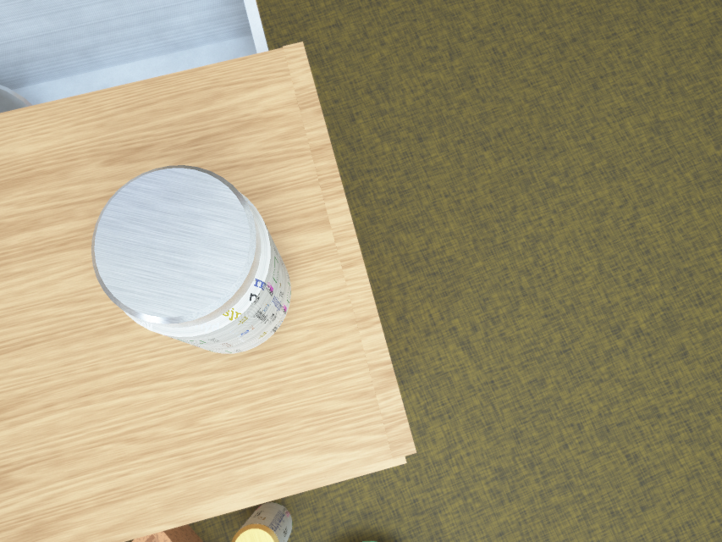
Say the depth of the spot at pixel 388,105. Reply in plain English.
The depth is 84.1 cm.
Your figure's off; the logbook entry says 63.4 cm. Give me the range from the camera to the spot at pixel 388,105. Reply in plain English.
From what you told me, 63.4 cm.
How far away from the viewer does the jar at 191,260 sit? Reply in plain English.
14.8 cm.
